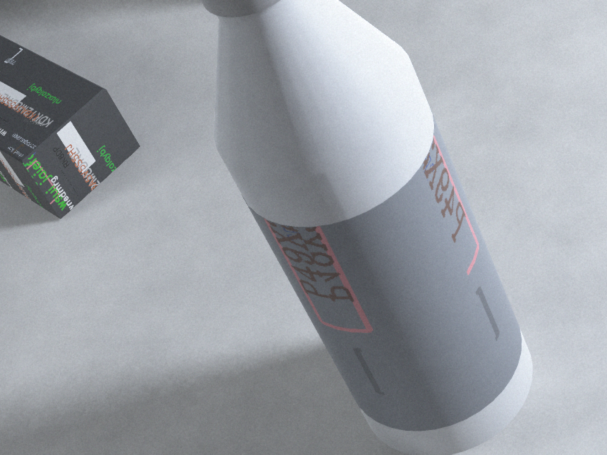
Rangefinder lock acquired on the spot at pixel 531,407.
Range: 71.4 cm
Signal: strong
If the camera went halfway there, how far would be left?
35.7 cm
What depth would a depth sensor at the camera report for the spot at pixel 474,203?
81.6 cm
